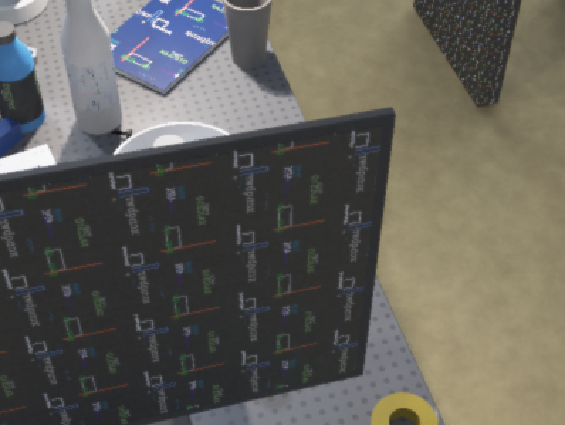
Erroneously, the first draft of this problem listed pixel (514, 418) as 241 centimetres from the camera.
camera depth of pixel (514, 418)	201 centimetres.
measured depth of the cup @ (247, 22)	129 centimetres.
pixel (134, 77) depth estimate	133 centimetres.
